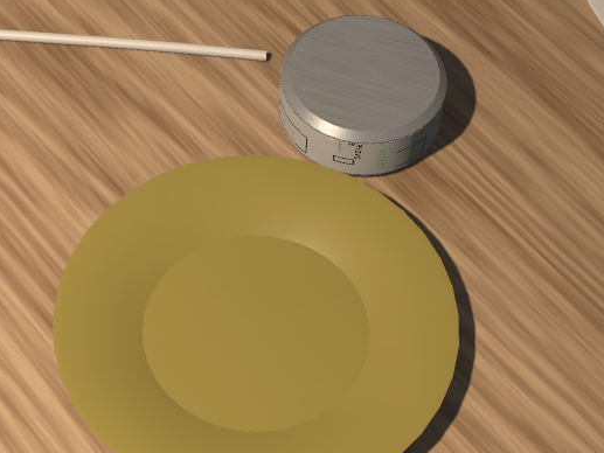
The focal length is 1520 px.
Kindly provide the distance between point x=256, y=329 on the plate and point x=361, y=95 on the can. 133 mm
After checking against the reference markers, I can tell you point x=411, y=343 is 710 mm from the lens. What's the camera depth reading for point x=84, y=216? 755 mm
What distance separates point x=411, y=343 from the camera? 710 mm
